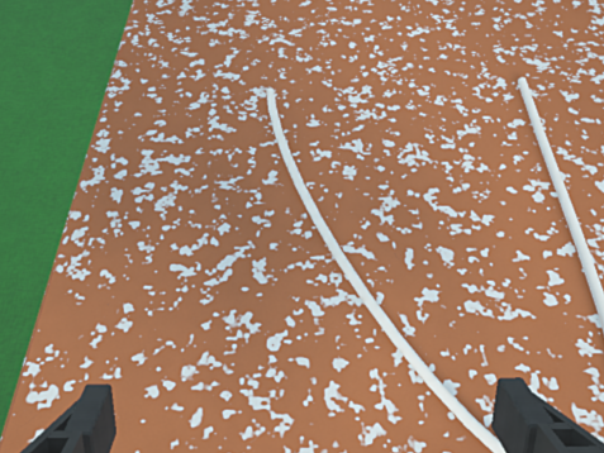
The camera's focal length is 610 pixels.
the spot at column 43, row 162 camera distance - 1322 millimetres
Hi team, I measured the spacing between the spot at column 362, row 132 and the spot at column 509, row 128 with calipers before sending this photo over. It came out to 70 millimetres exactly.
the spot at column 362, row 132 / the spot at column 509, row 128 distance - 70 millimetres
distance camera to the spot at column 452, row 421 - 196 millimetres
